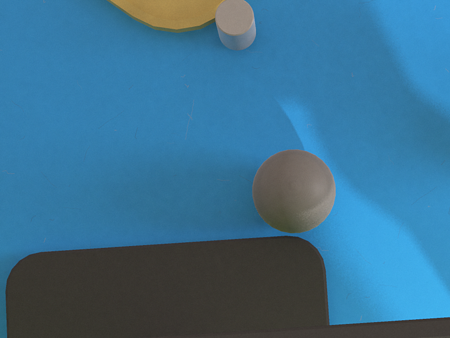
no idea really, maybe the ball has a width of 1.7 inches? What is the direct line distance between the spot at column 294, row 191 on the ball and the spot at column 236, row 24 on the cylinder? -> Somewhere around 4.8 inches.
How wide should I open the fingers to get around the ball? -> roughly 2.2 inches
